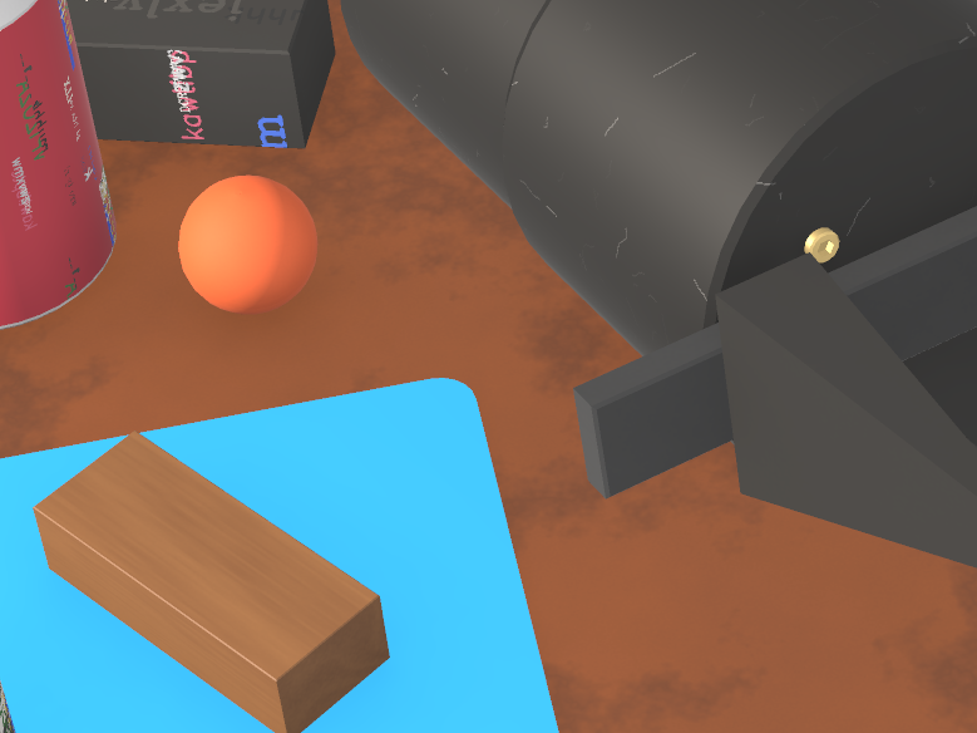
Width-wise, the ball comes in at 1.5 in.
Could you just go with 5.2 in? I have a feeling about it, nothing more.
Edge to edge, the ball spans 1.5 in.
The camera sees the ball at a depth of 35.7 in.
